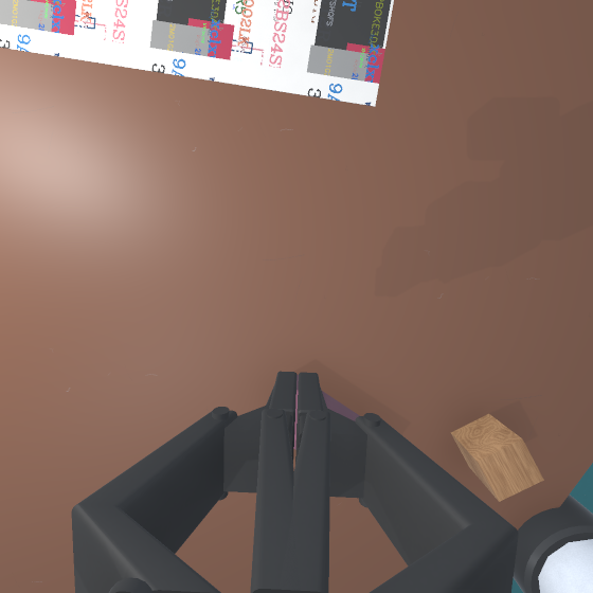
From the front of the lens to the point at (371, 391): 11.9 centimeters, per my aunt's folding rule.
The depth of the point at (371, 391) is 11.9 centimeters.
